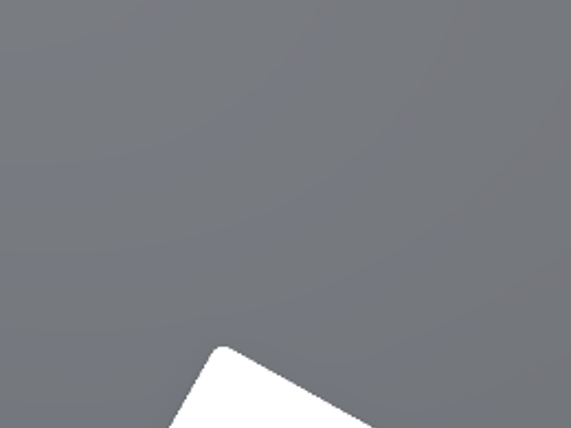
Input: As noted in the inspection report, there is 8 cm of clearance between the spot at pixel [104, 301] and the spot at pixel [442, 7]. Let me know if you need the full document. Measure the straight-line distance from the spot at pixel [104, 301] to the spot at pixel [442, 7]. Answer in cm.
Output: 8 cm
